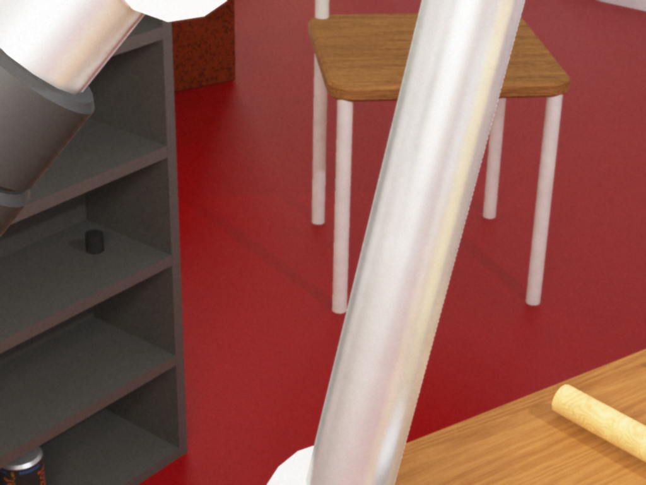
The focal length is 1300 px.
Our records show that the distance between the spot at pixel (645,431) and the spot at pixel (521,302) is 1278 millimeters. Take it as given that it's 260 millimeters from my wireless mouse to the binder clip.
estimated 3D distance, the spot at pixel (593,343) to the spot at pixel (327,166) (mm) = 765
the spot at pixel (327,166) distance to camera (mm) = 2560
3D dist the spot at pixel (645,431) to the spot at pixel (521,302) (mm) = 1278
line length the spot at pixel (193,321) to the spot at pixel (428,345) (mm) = 1454
